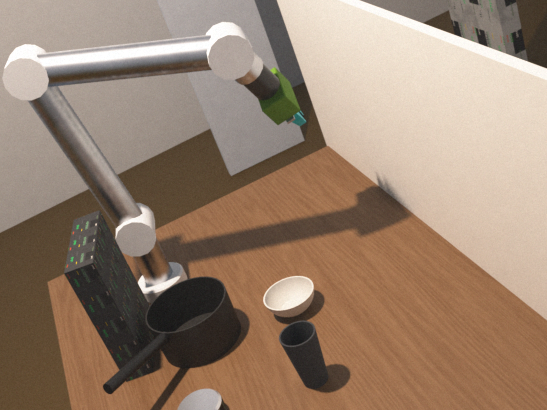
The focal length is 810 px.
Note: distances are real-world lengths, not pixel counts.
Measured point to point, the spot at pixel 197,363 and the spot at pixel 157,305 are 0.16m apart.
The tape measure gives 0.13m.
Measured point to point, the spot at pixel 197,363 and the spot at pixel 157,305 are 0.13m apart.
